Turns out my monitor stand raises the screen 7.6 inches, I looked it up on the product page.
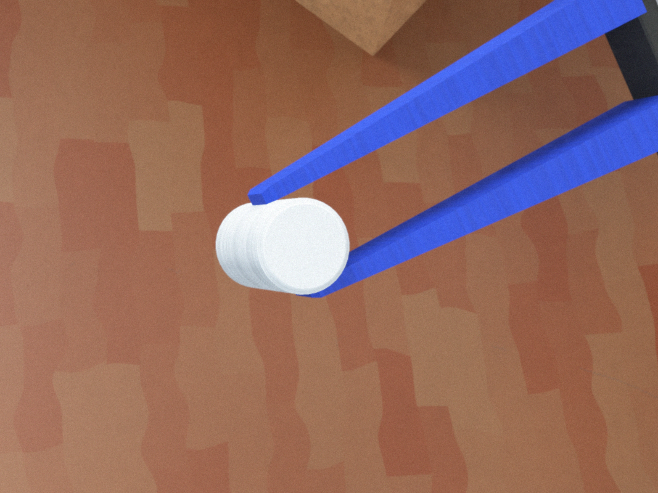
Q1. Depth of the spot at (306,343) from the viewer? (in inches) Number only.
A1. 18.3

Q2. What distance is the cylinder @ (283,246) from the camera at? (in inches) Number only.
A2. 10.6

